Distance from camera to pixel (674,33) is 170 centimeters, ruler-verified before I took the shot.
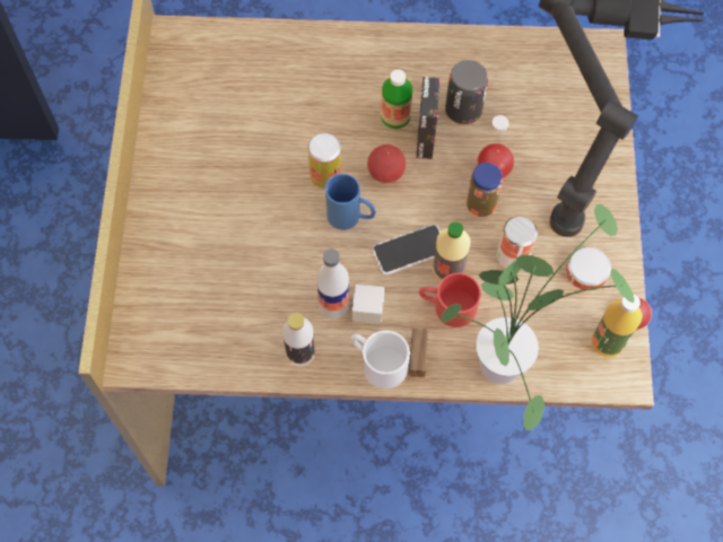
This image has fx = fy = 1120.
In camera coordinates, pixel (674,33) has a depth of 170 centimeters.
